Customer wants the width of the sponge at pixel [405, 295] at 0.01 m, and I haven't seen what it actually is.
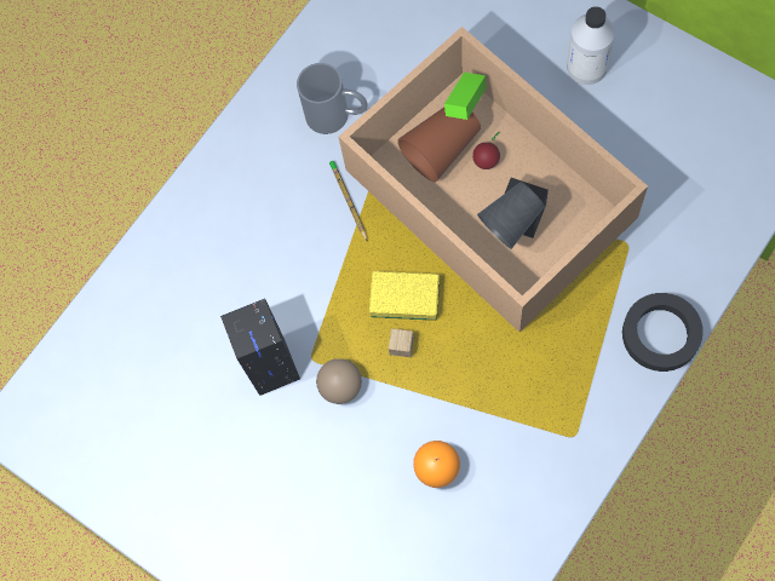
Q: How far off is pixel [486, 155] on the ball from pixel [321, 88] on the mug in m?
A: 0.29 m
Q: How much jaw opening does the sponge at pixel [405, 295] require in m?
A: 0.07 m
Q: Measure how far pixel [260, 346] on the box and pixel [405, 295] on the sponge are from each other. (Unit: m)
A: 0.28 m
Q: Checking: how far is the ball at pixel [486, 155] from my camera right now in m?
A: 1.96 m
